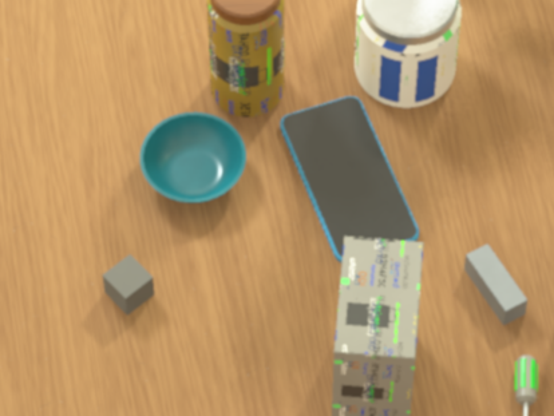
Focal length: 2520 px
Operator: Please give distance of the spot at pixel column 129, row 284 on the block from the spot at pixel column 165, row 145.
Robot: Looks like 0.15 meters.
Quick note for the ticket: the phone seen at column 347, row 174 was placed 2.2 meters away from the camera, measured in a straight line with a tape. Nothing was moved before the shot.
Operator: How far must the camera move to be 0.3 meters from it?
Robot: That would be 1.9 meters.
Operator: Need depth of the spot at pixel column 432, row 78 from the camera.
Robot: Depth: 2.21 meters.
